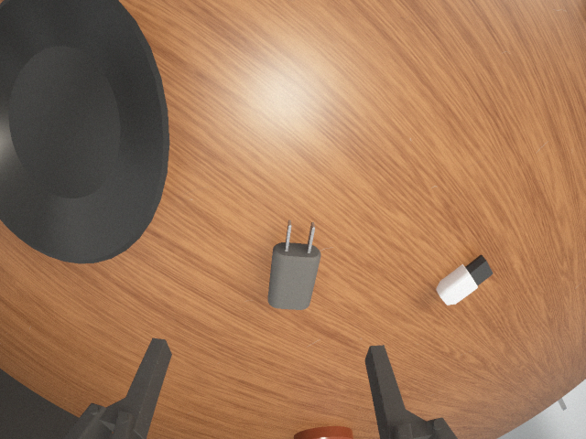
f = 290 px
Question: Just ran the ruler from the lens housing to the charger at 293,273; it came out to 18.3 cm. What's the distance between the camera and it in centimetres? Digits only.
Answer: 18.3

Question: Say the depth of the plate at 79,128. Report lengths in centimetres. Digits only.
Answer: 14.1

